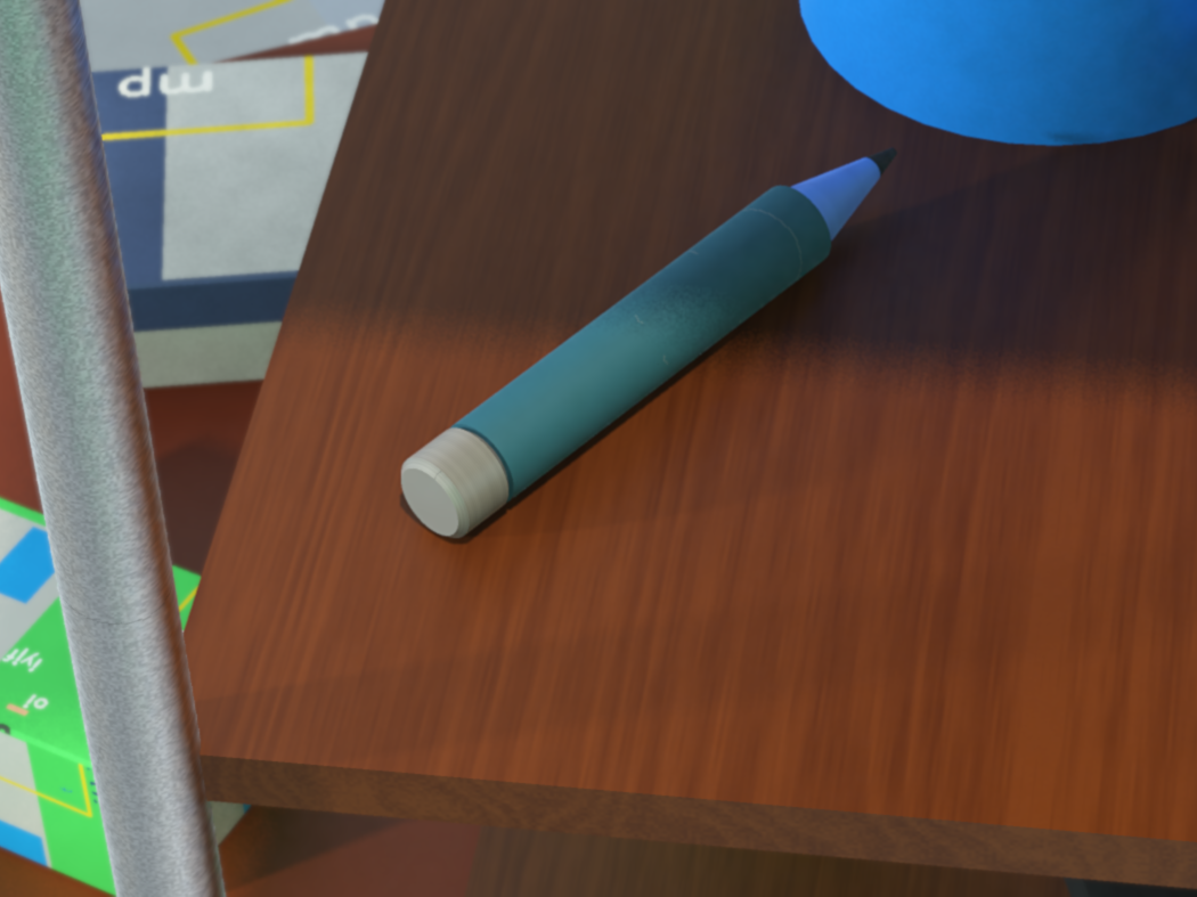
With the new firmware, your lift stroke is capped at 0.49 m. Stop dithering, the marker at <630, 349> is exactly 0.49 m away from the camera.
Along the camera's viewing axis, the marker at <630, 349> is 0.49 m out.
